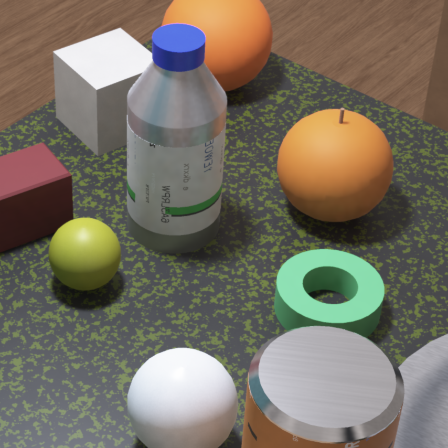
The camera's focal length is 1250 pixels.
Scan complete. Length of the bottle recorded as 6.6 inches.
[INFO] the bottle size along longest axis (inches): 6.6
